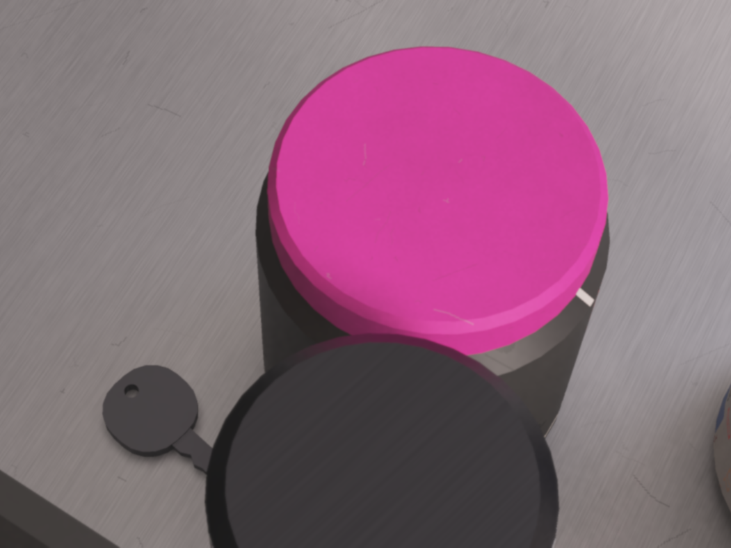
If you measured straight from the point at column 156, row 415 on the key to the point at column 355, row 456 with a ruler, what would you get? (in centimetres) 14.2cm
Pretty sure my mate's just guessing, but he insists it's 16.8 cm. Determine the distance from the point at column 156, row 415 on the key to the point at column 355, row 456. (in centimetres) 14.2cm
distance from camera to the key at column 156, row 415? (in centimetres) 42.3cm
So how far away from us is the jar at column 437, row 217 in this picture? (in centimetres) 34.6cm
